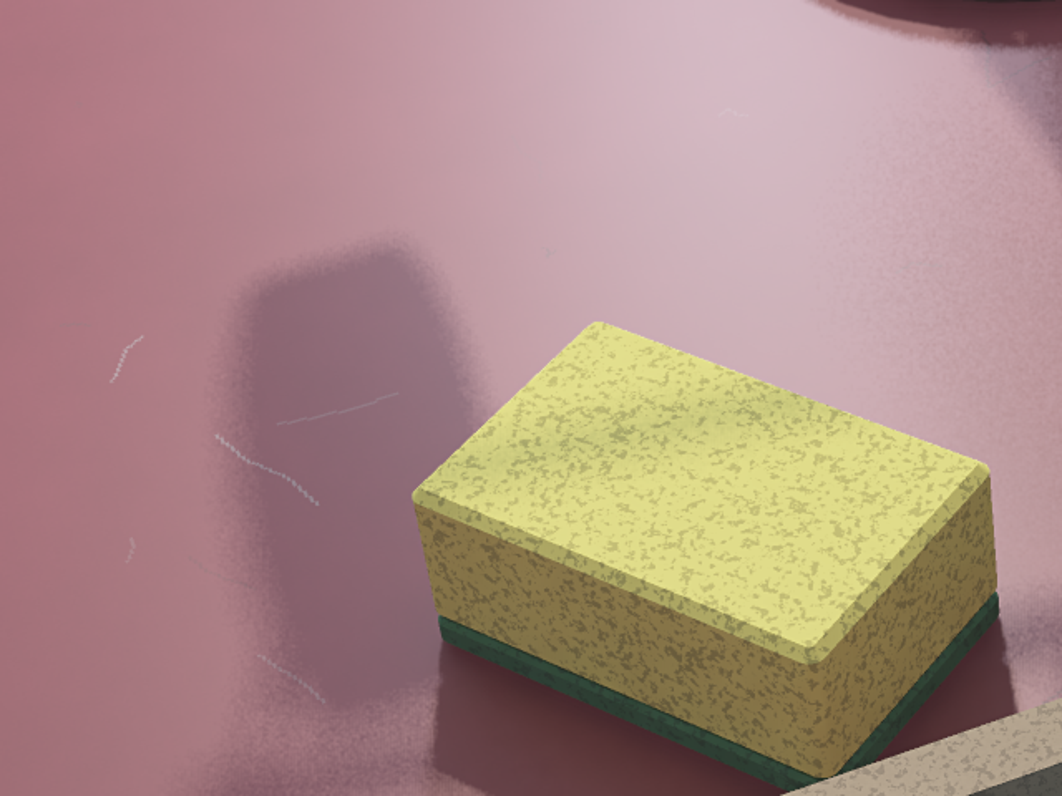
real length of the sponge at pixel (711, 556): 3.8 inches.
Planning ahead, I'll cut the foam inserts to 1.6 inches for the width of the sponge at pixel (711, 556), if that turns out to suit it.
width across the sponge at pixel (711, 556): 2.6 inches.
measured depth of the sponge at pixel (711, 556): 24.5 inches.
